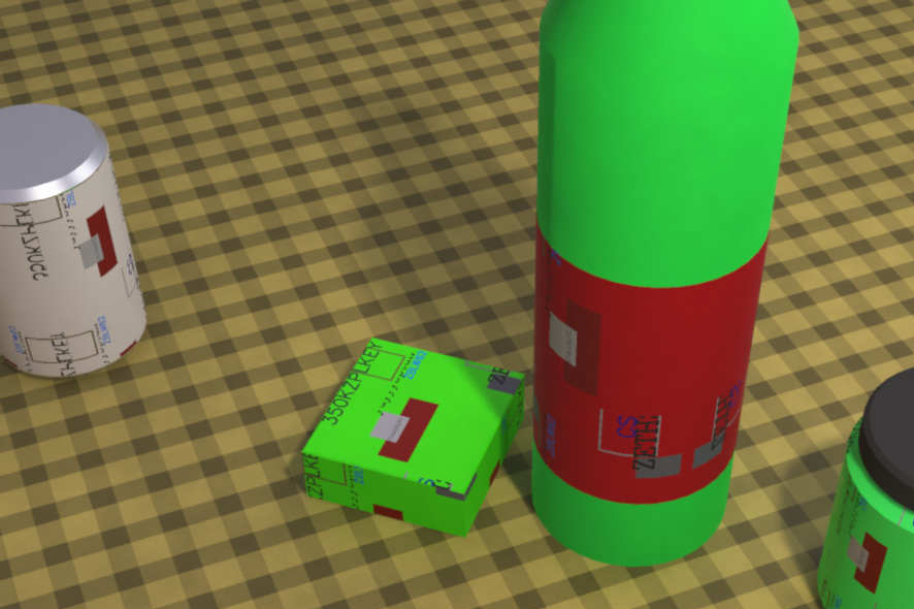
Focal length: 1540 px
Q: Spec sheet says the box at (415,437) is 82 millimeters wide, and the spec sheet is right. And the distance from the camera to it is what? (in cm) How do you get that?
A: Physical size = 8.2 cm (as stated)
Endpoints: (326, 411), (503, 458)
Size in pixels = sqrt((503 - 326)**2 + (458 - 411)**2) = 183 px
Distance from the camera = focal length * physical size / size in pixels = 1540 * 8.2 / 183 = 69.0 cm
